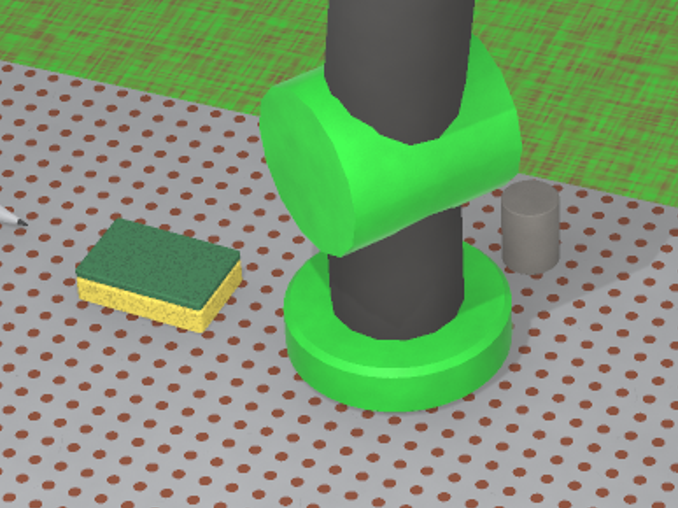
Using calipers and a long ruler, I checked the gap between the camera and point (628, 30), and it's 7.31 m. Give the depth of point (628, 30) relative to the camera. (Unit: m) 7.31 m
